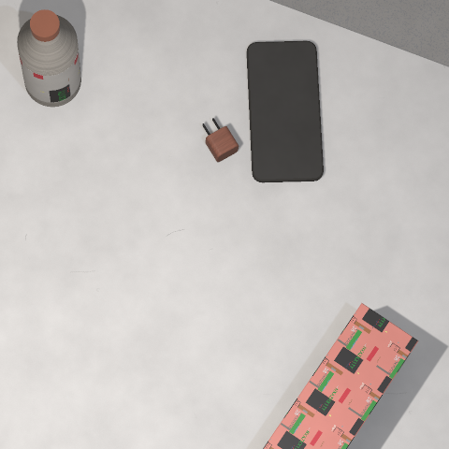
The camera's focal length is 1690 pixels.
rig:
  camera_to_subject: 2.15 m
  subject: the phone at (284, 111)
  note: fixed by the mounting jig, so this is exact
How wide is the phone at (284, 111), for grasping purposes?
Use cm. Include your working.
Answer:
Depth ≈ 215.0 cm, as given
Edge pixels: (249, 113), (319, 110)
Size in pixels = √((319 - 249)² + (113 - 110)²) = 70 px
Physical size = depth · size in pixels / focal length = 215.0 · 70 / 1690 = 8.9 cm
